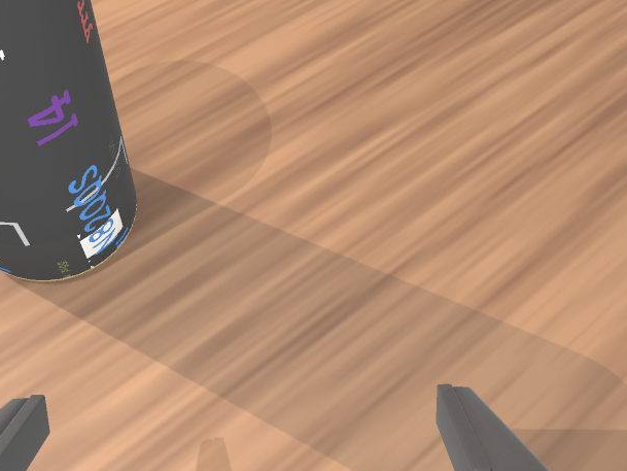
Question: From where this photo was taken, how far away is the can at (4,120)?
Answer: 13.9cm.

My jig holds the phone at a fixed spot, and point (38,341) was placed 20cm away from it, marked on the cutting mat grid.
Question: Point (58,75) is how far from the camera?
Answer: 14cm.

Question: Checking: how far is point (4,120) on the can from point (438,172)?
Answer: 15.3cm.

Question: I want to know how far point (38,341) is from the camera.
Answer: 20cm.

